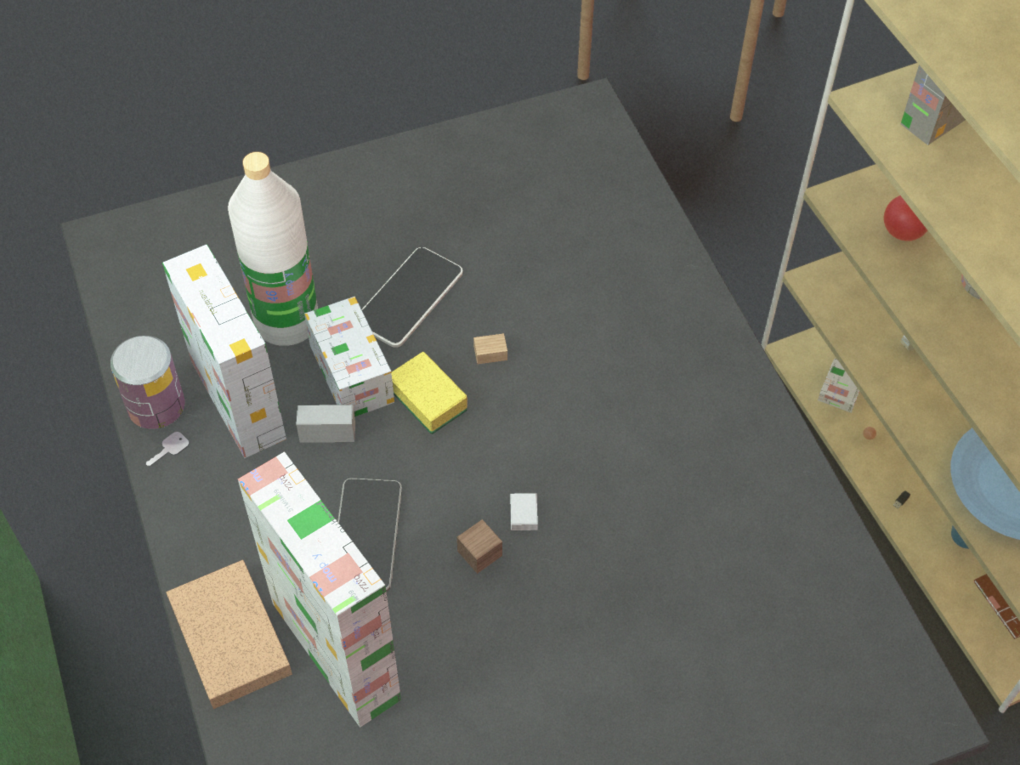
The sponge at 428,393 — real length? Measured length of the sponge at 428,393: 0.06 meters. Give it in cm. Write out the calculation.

True span ≈ 6.0 cm (as stated)
Answer: 6.0 cm
